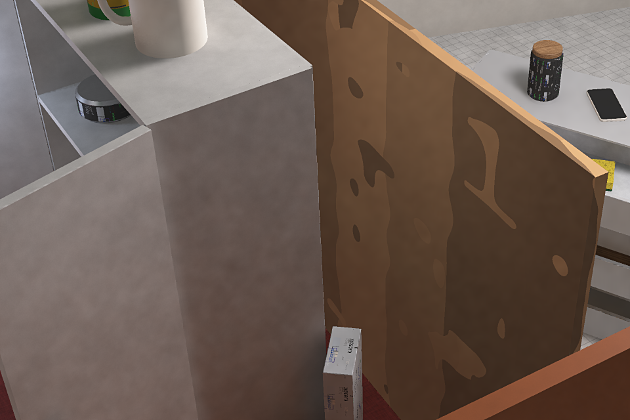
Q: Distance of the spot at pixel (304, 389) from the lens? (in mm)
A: 1481 millimetres.
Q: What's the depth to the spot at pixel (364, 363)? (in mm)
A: 2174 millimetres.
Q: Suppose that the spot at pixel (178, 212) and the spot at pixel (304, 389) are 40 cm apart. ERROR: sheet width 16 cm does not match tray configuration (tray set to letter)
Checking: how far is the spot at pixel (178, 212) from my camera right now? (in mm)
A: 1195 millimetres.
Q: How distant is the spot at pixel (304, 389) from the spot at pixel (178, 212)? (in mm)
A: 400 millimetres.
